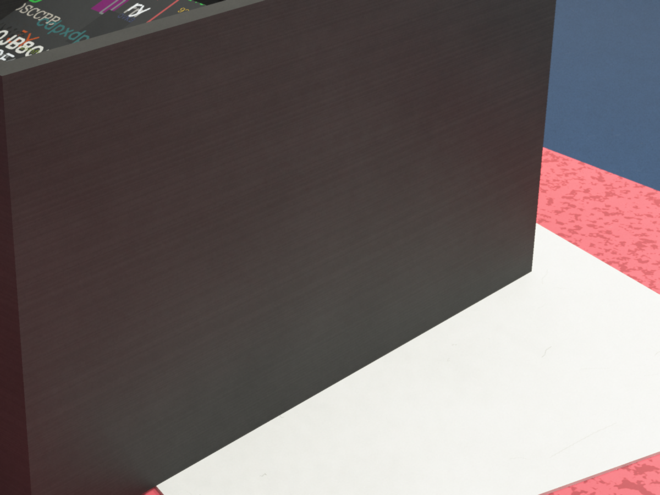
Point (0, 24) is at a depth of 0.634 m.
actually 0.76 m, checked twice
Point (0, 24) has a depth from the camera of 0.76 m.
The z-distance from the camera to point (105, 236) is 0.596 m.
